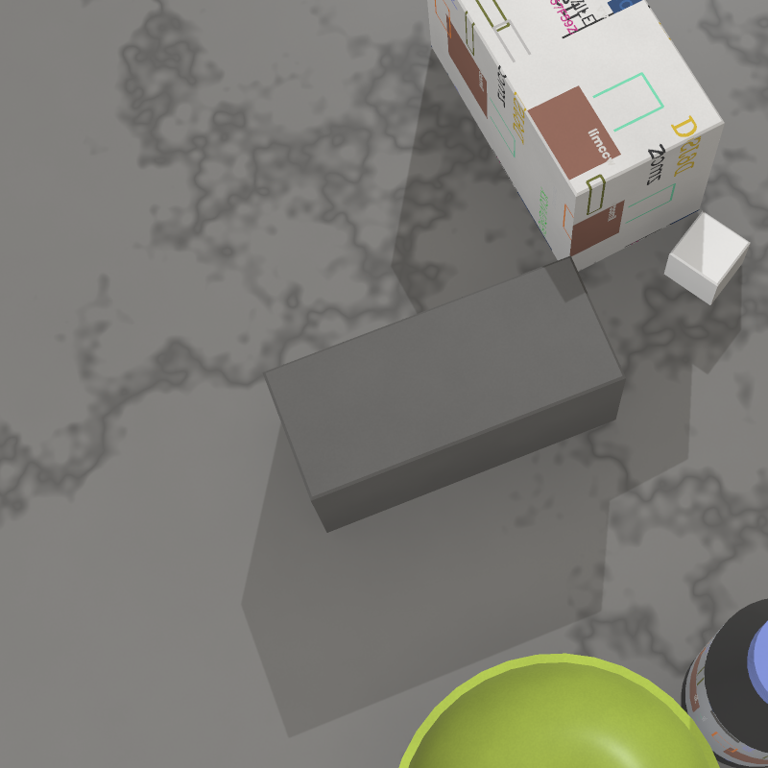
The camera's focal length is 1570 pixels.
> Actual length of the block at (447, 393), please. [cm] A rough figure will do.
11 centimetres
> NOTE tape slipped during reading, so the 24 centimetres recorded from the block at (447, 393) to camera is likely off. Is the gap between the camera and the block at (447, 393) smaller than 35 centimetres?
no
